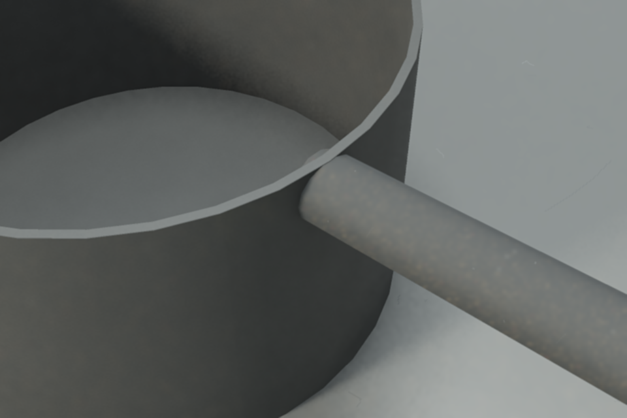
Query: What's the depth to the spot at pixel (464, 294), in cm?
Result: Close to 23.9 centimetres.
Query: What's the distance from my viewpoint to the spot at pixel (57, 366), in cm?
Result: About 30 centimetres from the camera.
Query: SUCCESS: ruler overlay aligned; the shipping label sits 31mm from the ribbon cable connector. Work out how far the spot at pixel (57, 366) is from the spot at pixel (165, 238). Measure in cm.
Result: The distance is about 6.8 centimetres.
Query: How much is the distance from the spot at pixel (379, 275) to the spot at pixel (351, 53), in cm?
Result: About 9.9 centimetres.
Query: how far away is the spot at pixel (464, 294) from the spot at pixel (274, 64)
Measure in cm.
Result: Somewhere around 22.7 centimetres.
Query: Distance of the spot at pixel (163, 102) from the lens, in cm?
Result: Its depth is about 46.1 centimetres.
